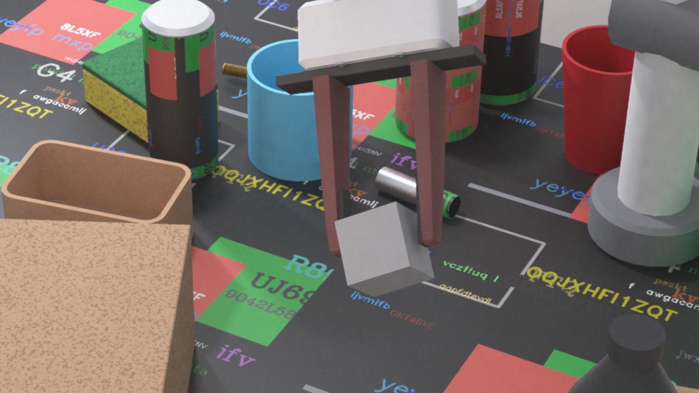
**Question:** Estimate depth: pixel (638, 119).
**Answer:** about 1.266 m

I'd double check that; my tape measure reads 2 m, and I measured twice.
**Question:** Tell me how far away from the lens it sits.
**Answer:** 2 m

